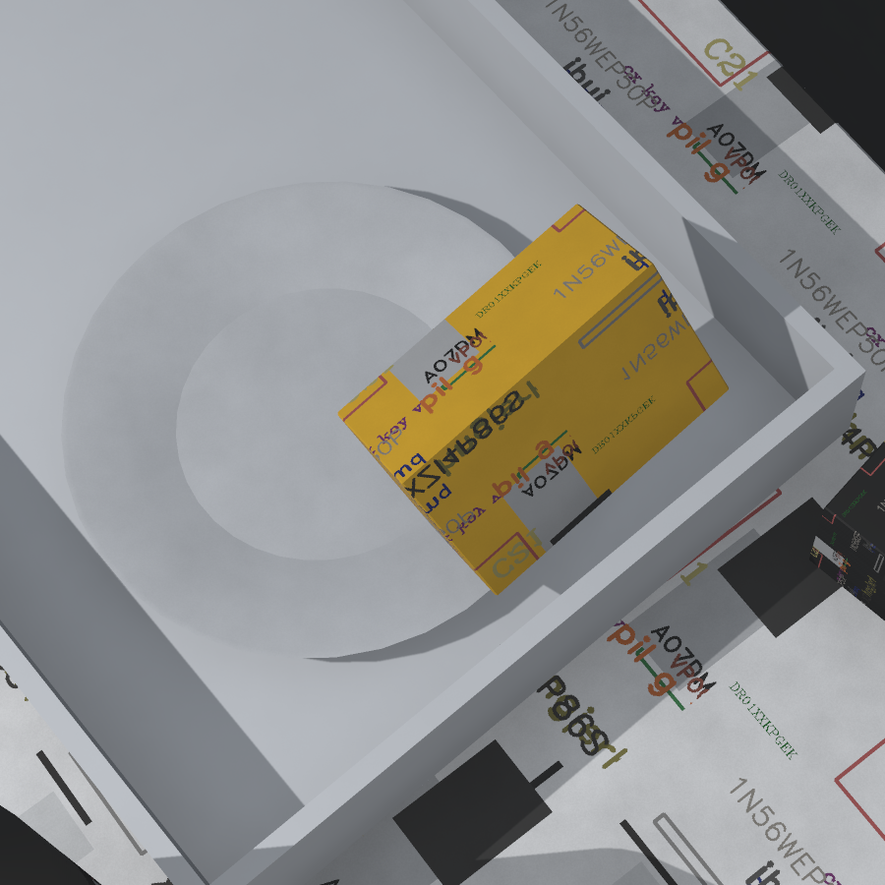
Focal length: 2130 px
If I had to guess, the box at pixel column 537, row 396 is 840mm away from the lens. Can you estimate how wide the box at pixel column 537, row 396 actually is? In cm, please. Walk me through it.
Depth ≈ 97.3 cm
Opposite edges: (415, 505), (666, 286)
Size in pixels = √((666 − 415)² + (505 − 286)²) = 333 px
True size = depth × size in pixels / focal length = 97.3 × 333 / 2130 = 15.2 cm
